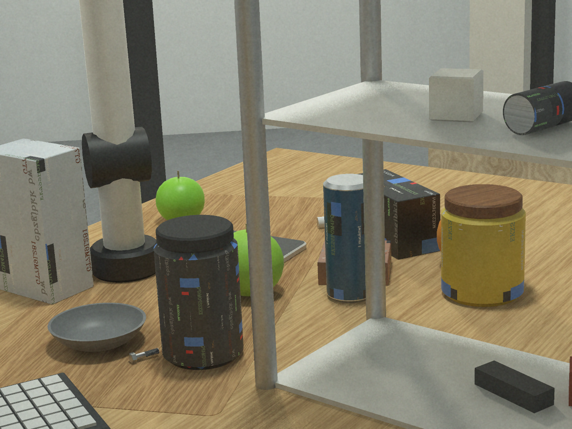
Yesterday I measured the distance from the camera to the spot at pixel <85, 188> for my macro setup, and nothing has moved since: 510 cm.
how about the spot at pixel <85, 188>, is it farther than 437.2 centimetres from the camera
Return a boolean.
True
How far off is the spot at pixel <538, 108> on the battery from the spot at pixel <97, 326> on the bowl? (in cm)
68 centimetres
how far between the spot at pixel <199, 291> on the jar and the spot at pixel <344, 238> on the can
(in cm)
26.6 centimetres
